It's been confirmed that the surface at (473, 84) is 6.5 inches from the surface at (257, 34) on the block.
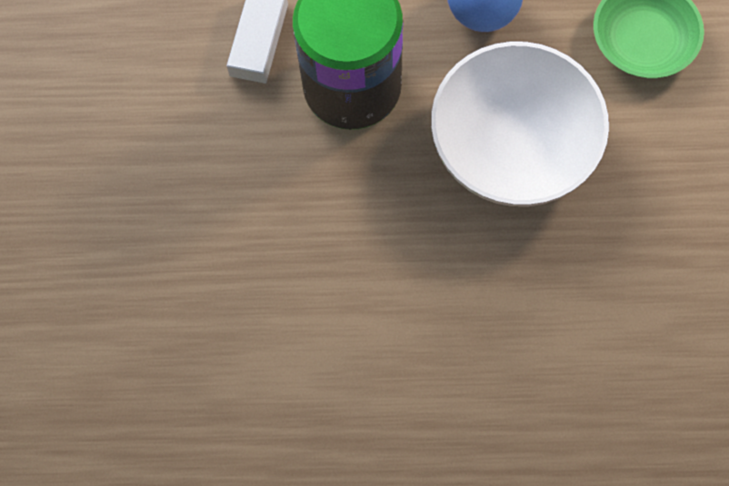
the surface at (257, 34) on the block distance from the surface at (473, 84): 6.5 inches
